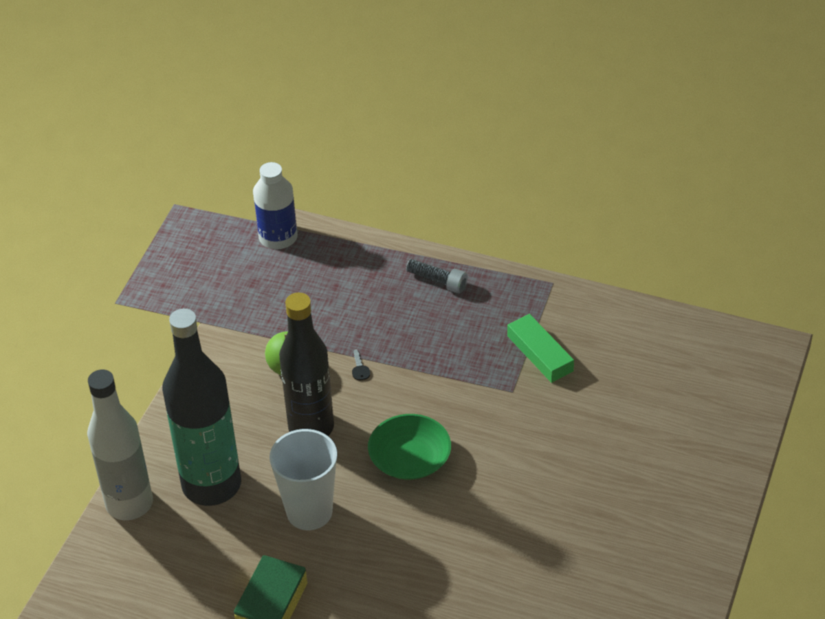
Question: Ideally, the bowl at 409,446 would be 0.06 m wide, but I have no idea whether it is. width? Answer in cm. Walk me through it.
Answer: Distance from the camera ≈ 226.4 cm
Endpoints: (368, 446), (450, 446)
Size in the image = 450 - 368 = 82 px
Focal length ≈ 1790 px
Real size = distance from the camera * size in the image / focal length = 226.4 * 82 / 1790 = 10.4 cm
